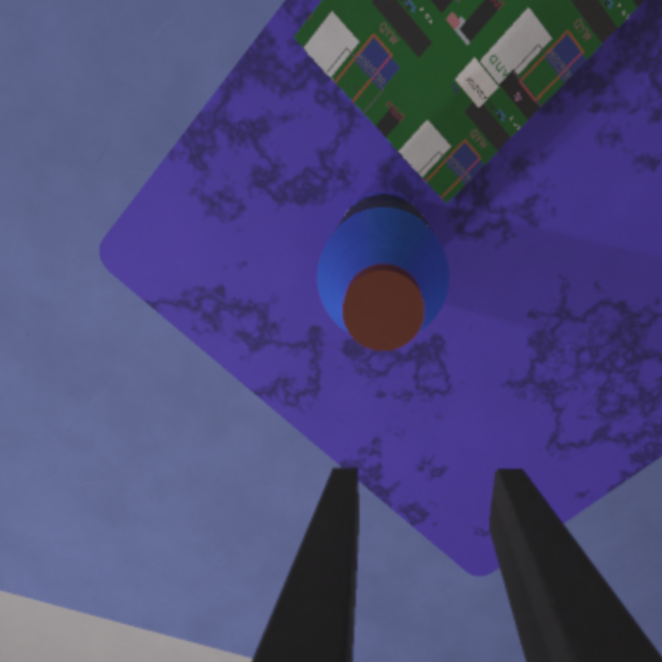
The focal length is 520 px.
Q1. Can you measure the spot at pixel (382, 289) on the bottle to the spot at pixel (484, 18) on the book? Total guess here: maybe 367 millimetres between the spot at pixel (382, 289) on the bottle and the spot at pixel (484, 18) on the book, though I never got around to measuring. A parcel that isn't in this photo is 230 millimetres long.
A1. about 199 millimetres

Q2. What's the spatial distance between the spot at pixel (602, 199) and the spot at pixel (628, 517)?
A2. about 261 millimetres

